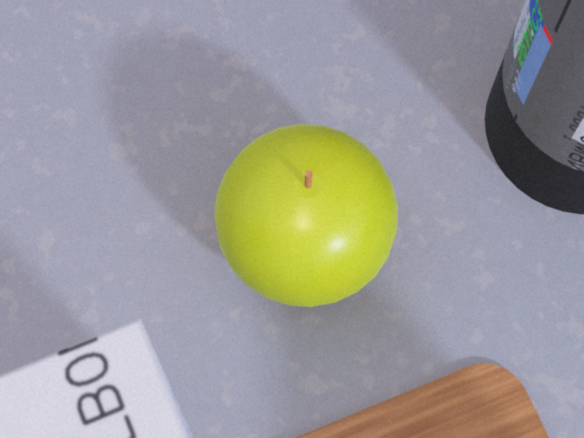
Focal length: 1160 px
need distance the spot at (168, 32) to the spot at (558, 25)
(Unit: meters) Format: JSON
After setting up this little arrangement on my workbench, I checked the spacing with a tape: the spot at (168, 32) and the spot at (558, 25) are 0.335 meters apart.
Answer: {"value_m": 0.335}
